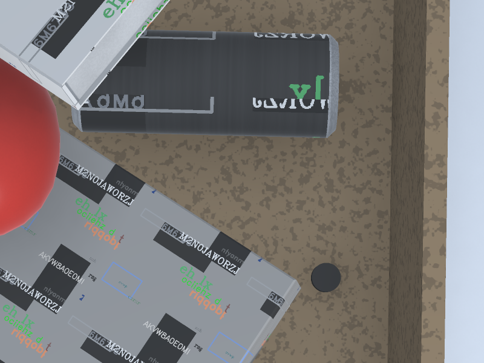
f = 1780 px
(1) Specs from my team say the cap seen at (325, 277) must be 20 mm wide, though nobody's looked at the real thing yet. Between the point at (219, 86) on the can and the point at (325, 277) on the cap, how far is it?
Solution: 116 mm
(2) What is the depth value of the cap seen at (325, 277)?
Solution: 918 mm
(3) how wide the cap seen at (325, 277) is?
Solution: 15 mm
